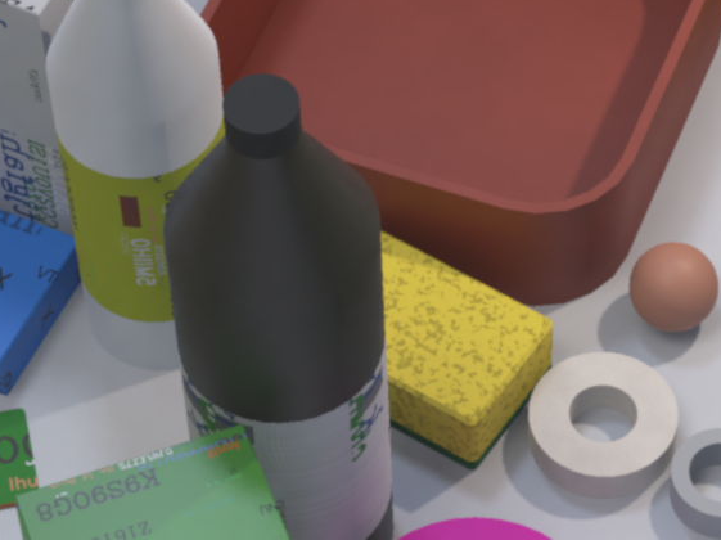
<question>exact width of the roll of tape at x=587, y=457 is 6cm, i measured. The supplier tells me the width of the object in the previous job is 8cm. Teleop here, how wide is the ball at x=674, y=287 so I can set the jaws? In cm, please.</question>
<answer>4cm wide.</answer>
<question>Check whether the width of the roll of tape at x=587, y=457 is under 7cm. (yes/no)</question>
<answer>yes</answer>
